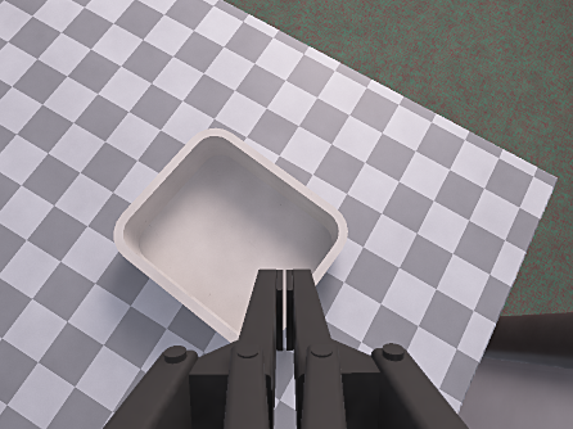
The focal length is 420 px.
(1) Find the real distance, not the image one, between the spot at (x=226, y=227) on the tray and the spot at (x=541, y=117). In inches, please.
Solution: ~51 inches
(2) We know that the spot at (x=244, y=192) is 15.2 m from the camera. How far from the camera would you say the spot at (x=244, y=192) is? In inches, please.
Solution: It looks closer to 15.2 inches, so I'd double-check that 15.2 m.
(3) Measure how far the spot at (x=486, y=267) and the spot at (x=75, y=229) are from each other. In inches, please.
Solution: ~14.7 inches
